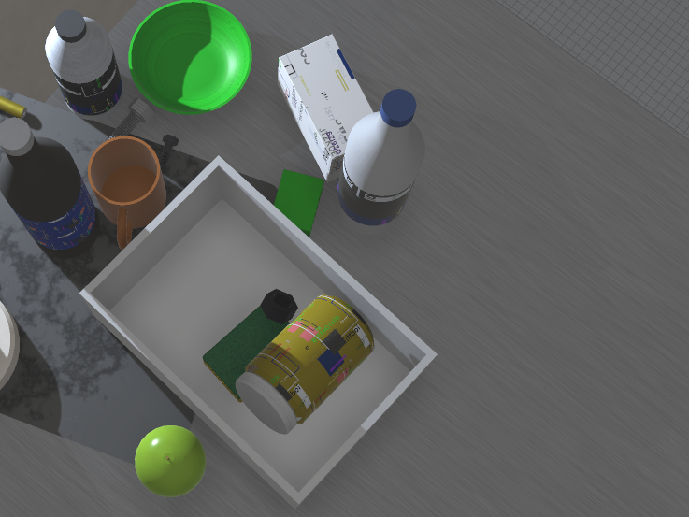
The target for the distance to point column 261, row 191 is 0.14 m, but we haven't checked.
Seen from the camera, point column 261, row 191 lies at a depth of 1.36 m.
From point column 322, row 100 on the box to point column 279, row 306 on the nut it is 0.23 m.
